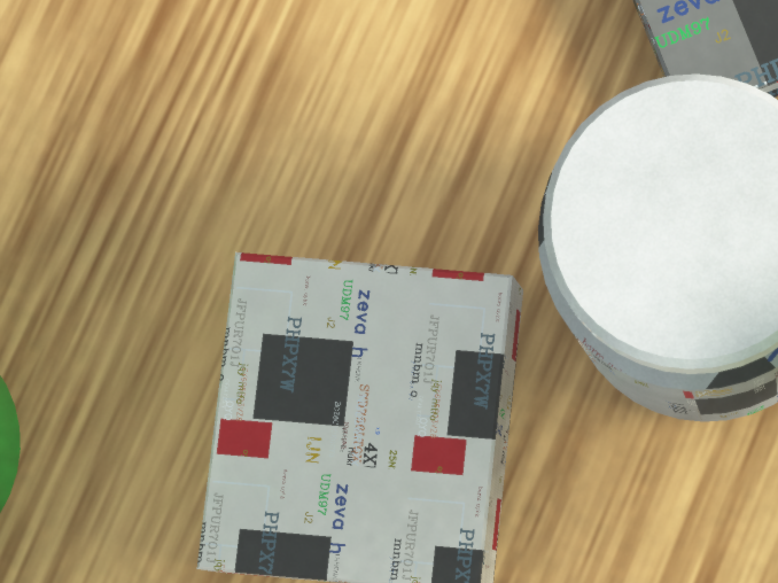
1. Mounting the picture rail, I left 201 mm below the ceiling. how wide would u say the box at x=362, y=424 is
The box at x=362, y=424 measures 76 mm across.
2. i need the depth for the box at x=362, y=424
Seen from the camera, the box at x=362, y=424 lies at a depth of 660 mm.
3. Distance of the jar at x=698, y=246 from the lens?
The camera depth at the jar at x=698, y=246 is 584 mm.
